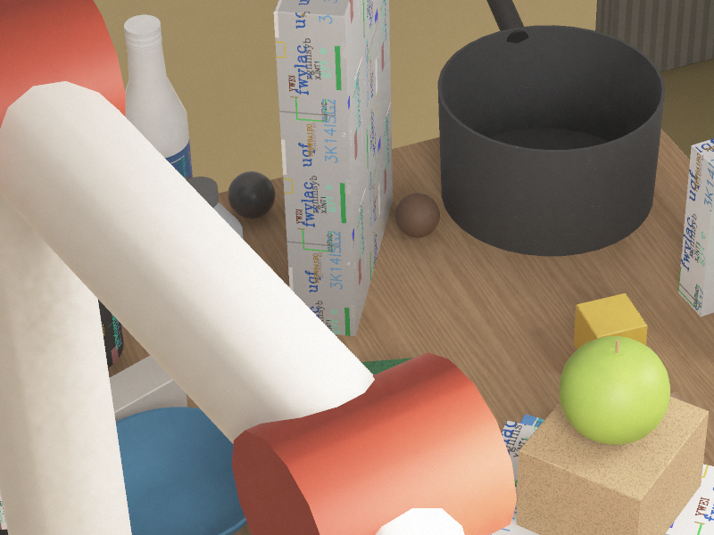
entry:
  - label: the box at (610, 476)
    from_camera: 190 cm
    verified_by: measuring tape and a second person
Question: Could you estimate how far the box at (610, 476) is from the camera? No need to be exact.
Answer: 190 cm.

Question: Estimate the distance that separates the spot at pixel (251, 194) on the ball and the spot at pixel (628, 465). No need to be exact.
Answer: 71 cm.

